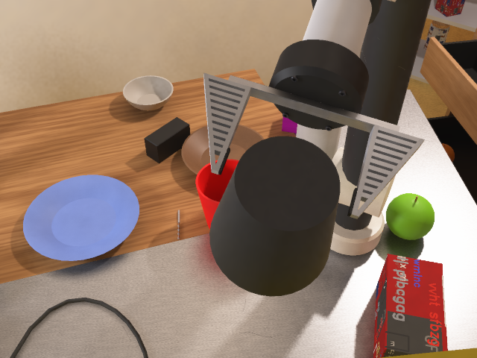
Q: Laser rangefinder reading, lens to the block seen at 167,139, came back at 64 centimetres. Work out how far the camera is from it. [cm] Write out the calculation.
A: Distance ≈ 64.0 cm, as given
Answer: 64.0 cm
